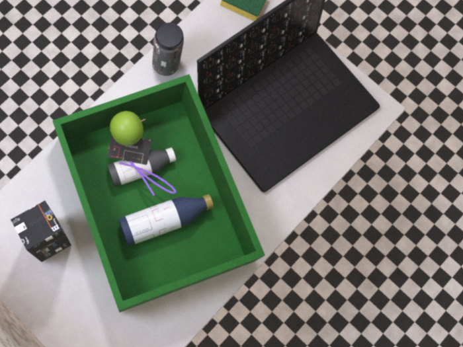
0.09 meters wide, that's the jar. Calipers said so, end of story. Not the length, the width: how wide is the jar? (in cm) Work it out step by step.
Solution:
True size = 9.0 cm (from the question)
No estimate is needed, so the answer is 9.0 cm.
